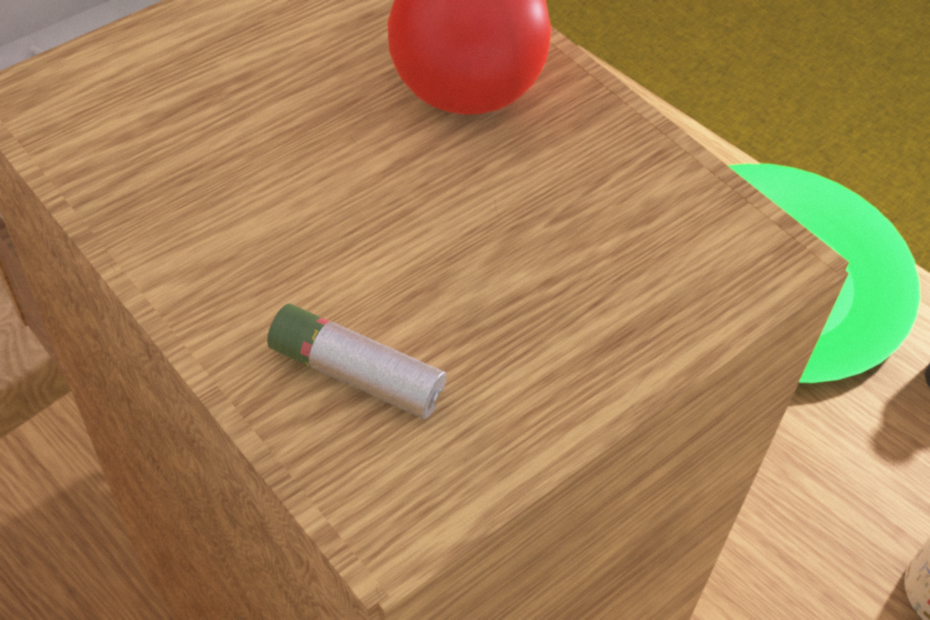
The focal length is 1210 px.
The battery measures 0.018 meters across.
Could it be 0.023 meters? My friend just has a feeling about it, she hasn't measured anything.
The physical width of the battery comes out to 0.018 meters.
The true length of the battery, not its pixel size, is 0.067 meters.
